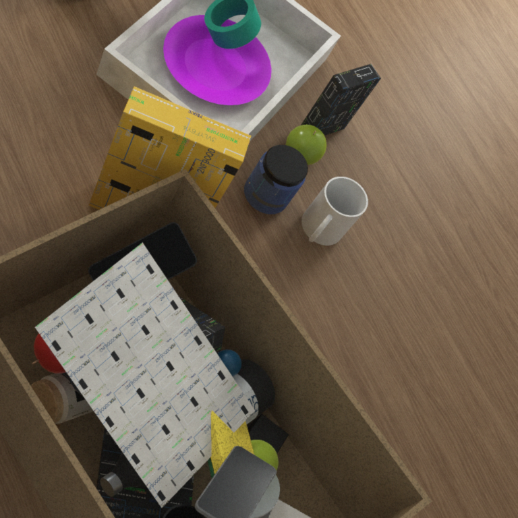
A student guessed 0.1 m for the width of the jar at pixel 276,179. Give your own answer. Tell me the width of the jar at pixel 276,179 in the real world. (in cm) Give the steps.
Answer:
Distance from the camera ≈ 164.8 cm
Opposite edges: (256, 166), (296, 192)
Apparent size = sqrt((296 - 256)^2 + (192 - 166)^2) = 48 px
Focal length ≈ 940 px
Actual size = distance from the camera * apparent size / focal length = 164.8 * 48 / 940 = 8.4 cm
